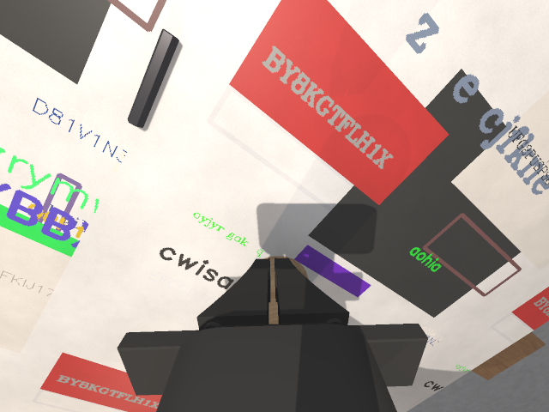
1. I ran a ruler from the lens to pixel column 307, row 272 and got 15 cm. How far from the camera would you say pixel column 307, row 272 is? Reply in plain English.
Depth: 15 cm.
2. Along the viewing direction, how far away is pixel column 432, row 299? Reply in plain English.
The depth is 17 cm.
